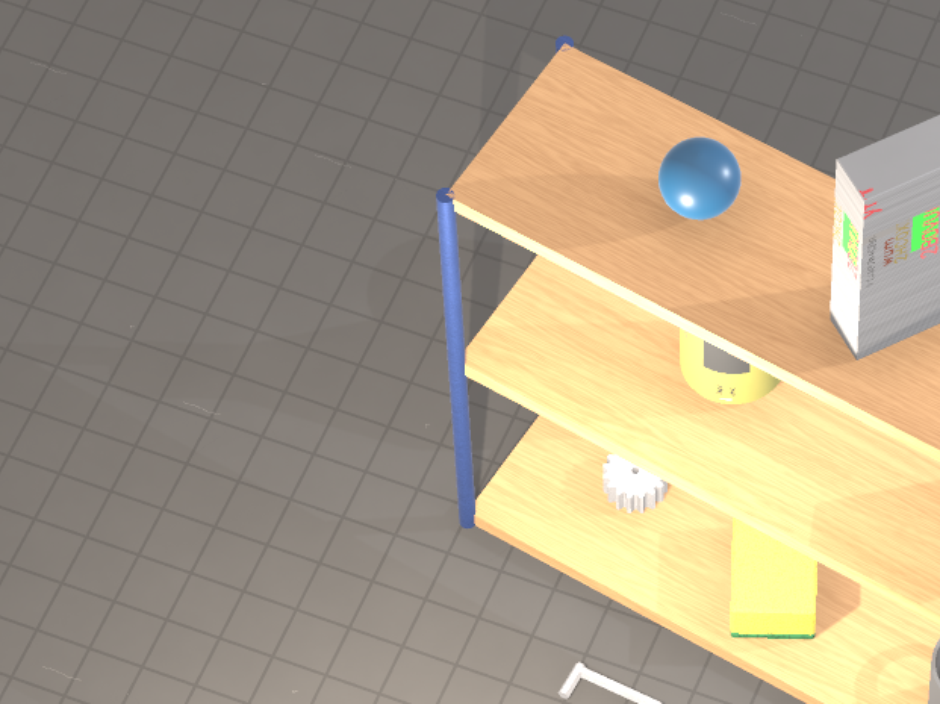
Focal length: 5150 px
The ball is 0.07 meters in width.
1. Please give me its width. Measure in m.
0.07 meters
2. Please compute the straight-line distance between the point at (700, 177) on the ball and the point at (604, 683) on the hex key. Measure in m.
0.64 meters
